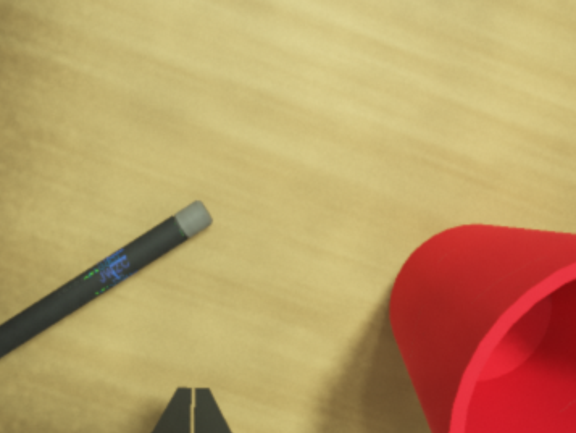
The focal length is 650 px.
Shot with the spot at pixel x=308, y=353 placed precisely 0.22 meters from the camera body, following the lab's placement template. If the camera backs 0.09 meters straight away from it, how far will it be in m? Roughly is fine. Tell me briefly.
That would be 0.31 meters.
